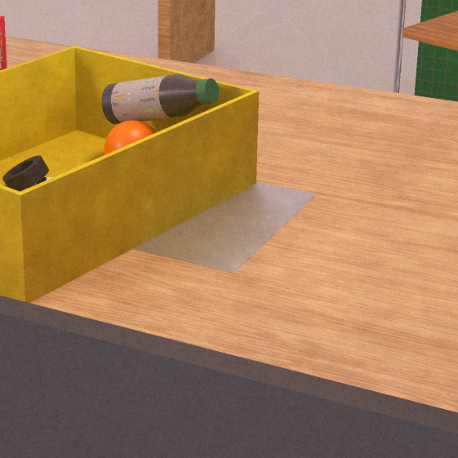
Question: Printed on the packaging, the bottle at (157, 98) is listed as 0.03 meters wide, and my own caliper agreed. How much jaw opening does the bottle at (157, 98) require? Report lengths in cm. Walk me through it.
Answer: Actual span = 3.0 cm (your figure)
So the width is 3.0 cm.
